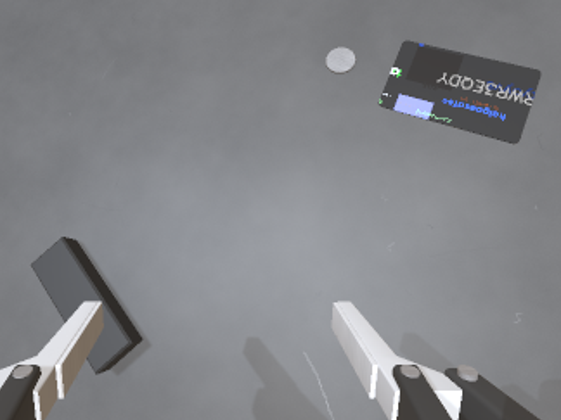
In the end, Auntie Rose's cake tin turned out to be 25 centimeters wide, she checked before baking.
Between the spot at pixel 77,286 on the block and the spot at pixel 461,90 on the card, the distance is 28.5 centimeters.
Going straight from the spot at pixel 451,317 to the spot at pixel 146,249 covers 19.4 centimeters.
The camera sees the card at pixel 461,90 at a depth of 26.1 centimeters.
